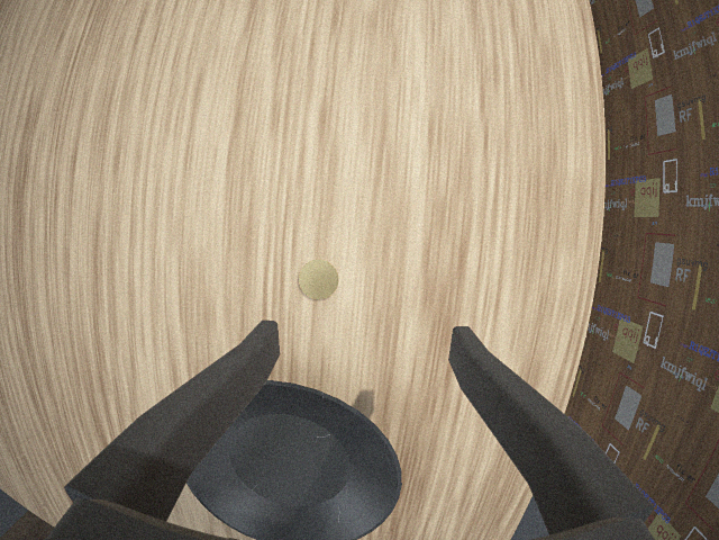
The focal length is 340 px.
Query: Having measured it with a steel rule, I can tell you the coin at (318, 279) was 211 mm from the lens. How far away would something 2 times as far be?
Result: 422 mm
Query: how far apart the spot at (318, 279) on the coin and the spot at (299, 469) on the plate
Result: Around 148 mm
